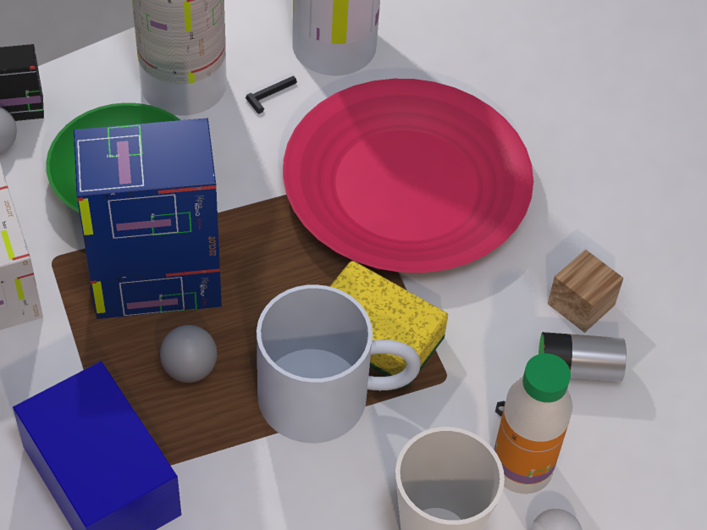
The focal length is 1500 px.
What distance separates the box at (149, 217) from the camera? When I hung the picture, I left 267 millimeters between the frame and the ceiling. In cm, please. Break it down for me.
Actual size ≈ 9.7 cm
Edge pixels: (81, 224), (216, 212)
Size in pixels = √((216 − 81)² + (224 − 212)²) = 136 px
Distance from the camera = focal length × actual size ÷ size in pixels = 1500 × 9.7 ÷ 136 = 107.0 cm
